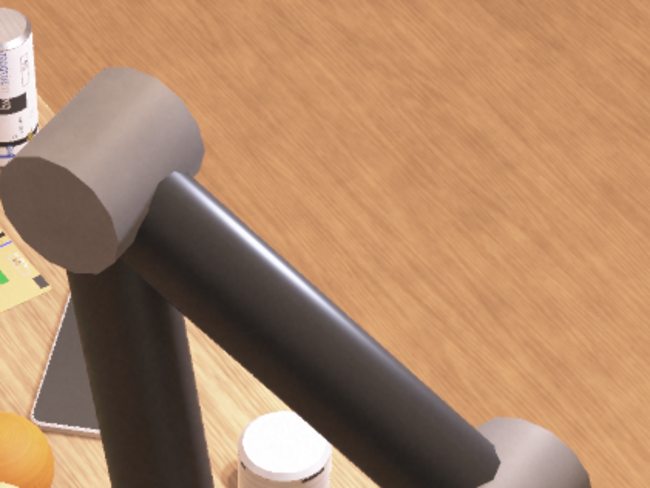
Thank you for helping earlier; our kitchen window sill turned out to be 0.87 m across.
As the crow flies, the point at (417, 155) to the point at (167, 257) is 2.3 m.
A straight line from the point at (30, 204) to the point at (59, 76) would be 2.5 m long.
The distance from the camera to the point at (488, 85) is 4 m.
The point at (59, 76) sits 4 m from the camera.
